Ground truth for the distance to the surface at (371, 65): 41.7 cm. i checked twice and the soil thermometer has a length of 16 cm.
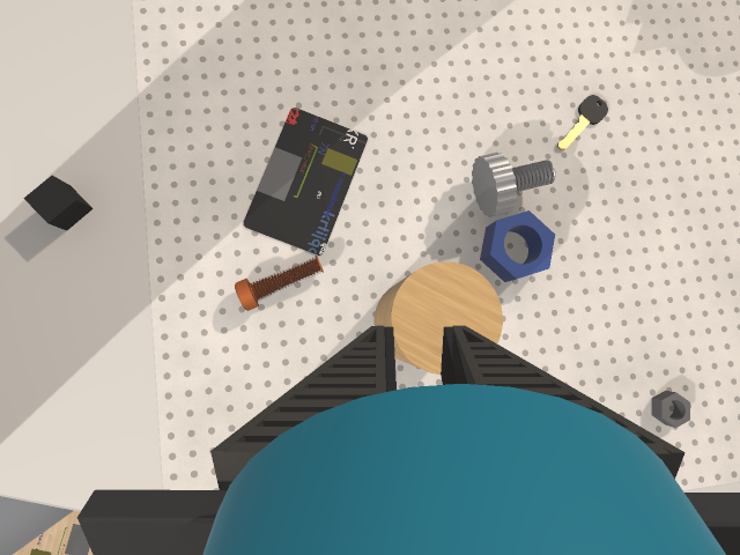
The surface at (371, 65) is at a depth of 41.7 cm.
